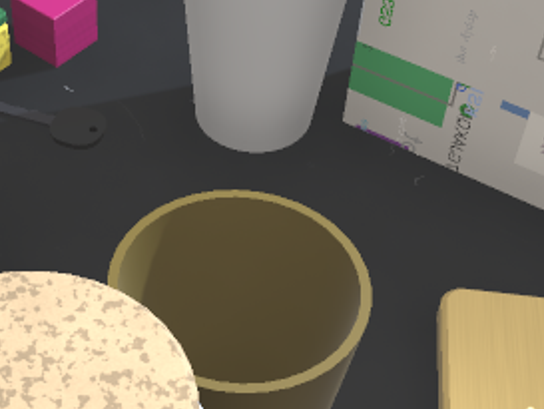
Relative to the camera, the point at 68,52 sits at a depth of 0.546 m.
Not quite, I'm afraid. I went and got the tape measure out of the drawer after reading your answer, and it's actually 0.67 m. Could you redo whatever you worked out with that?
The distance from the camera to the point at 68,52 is 0.67 m.
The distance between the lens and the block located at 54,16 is 0.645 m.
